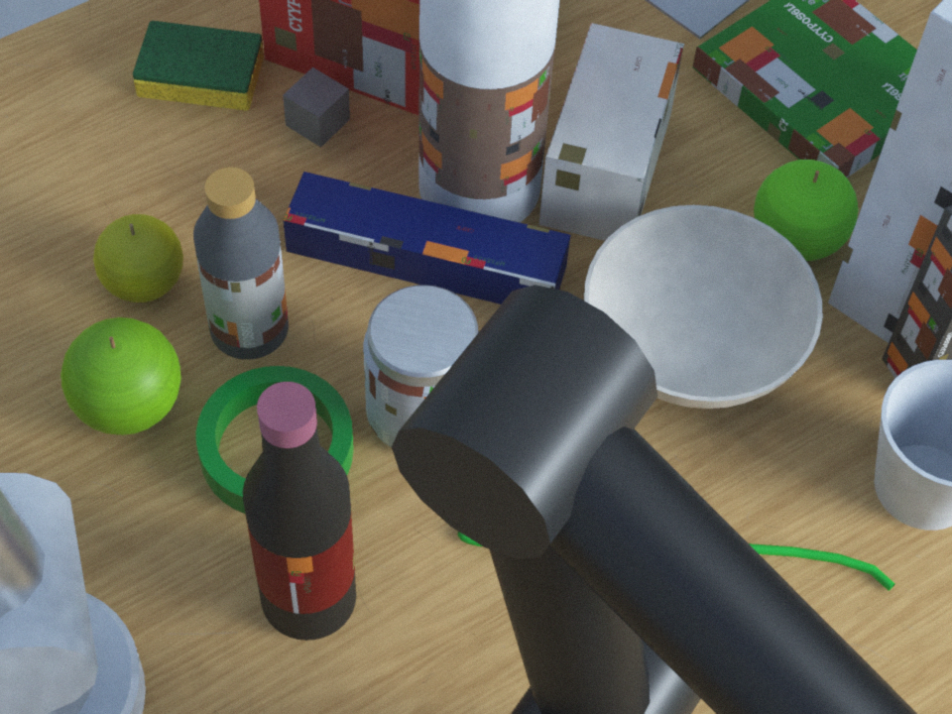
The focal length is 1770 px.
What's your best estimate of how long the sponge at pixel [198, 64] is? Approximately 0.09 m.
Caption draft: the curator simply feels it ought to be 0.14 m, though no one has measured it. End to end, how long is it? About 0.09 m.
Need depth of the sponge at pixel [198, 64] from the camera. Maybe 1.3 m.
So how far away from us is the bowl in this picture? Roughly 1.22 m.
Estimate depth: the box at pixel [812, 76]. Its depth is about 1.3 m.
